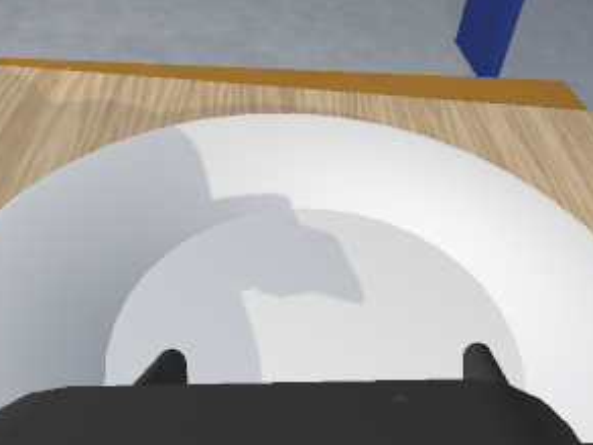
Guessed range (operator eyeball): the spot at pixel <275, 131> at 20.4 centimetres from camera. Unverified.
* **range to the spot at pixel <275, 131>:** 23.7 centimetres.
